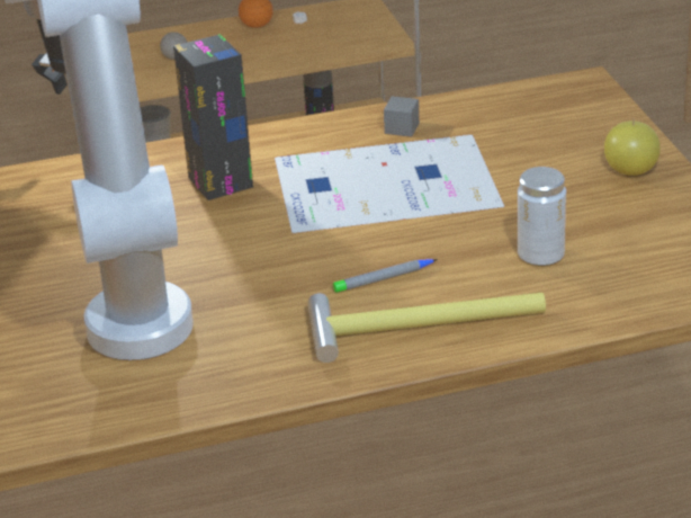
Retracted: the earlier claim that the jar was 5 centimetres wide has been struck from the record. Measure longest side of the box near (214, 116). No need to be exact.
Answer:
About 23 centimetres
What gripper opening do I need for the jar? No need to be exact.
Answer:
About 6 centimetres
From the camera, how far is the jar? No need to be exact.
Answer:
About 213 centimetres
